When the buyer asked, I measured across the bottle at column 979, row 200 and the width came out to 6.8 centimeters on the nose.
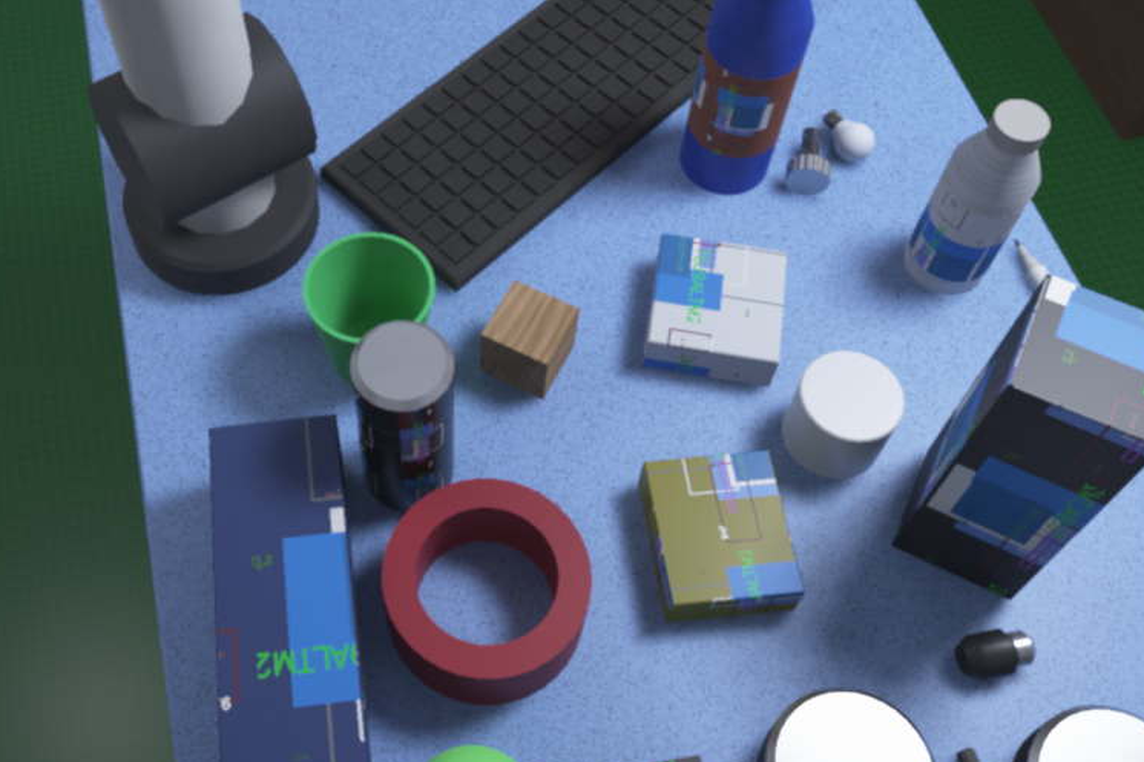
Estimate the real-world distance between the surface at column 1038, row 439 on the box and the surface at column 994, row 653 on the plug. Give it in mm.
200
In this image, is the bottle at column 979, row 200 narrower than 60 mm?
No
